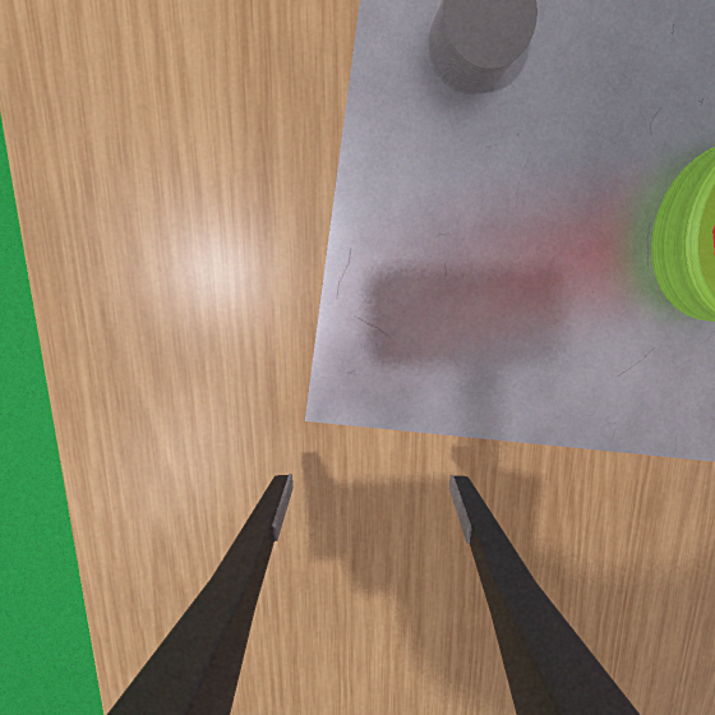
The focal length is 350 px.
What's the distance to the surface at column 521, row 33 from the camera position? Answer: 138 mm.
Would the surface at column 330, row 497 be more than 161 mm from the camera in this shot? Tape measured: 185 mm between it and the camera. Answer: Yes.
